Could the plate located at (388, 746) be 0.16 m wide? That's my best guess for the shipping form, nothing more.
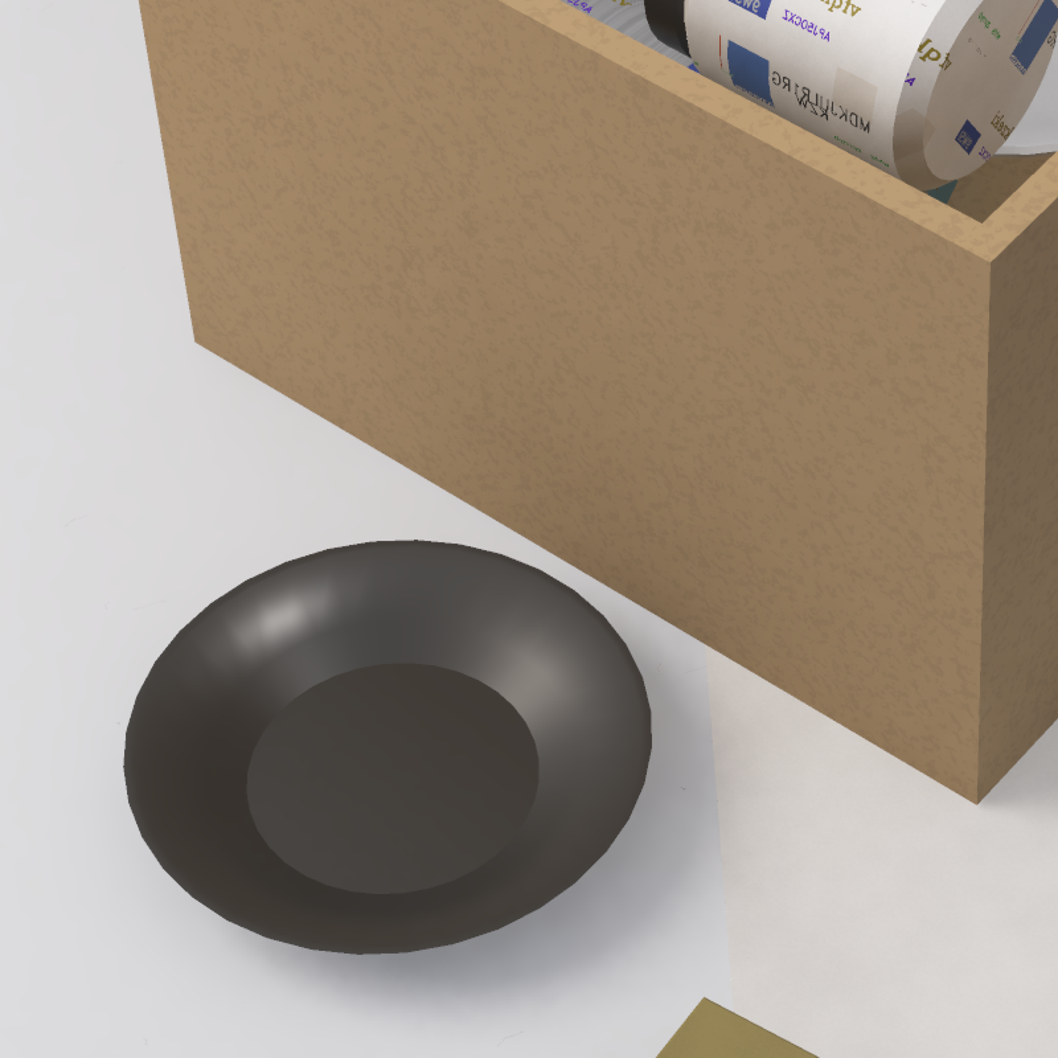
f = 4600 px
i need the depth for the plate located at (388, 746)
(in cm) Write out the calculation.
True size ≈ 14.8 cm
Endpoints: (127, 790), (648, 703)
Apparent size = √((648 − 127)² + (790 − 703)²) = 528 px
Depth = focal length × true size ÷ apparent size = 4600 × 14.8 ÷ 528 = 128.9 cm
